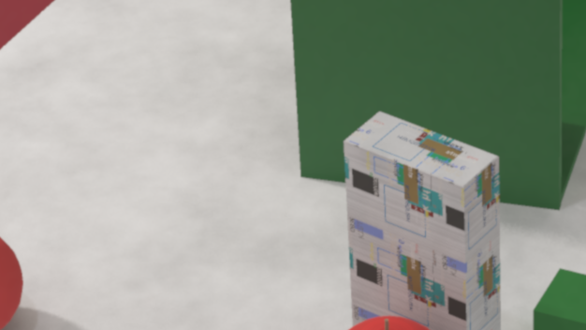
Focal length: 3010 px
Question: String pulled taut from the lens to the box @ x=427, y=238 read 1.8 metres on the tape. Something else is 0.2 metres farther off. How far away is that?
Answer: 2 metres

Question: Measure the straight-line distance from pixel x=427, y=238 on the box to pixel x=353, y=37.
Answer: 0.21 metres

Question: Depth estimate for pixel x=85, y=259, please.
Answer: 1.98 metres

